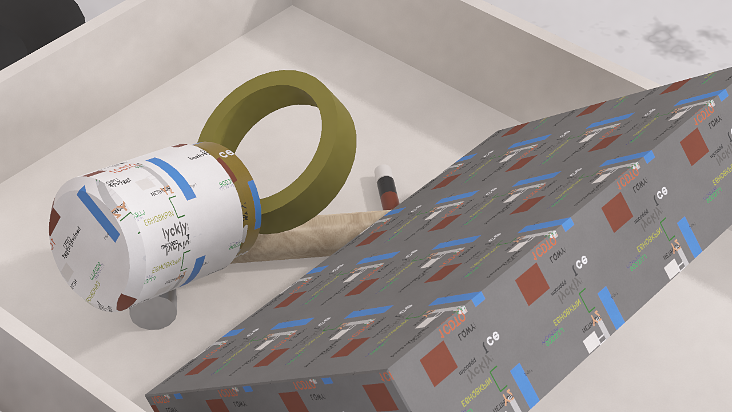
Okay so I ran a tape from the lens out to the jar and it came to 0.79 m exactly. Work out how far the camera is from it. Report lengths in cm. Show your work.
Distance from the camera = 79.0 cm (your figure)
No estimate is needed, so the answer is 79.0 cm.
